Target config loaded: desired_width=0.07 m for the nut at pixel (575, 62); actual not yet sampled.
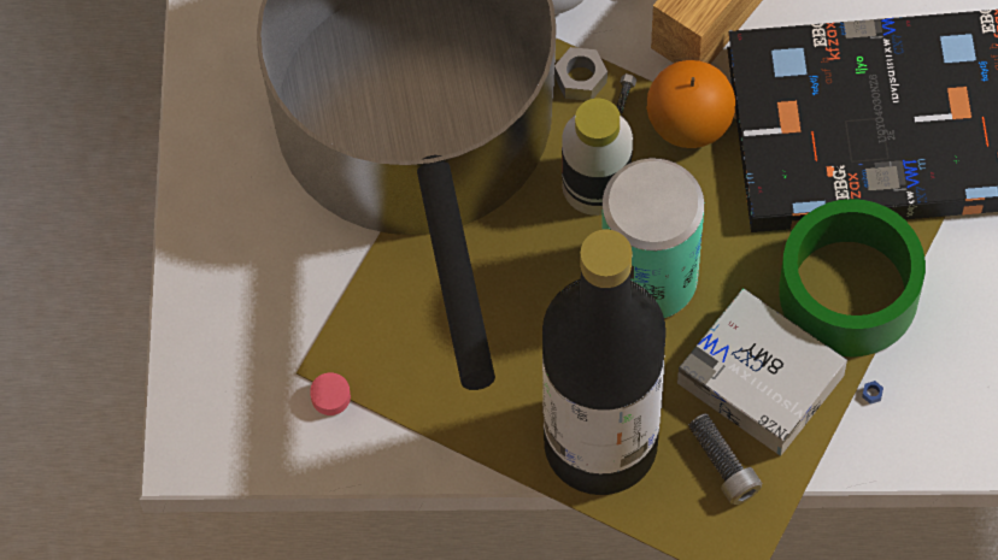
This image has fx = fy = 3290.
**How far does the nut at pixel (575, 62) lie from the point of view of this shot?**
2.3 m.

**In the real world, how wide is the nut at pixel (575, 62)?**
0.04 m.

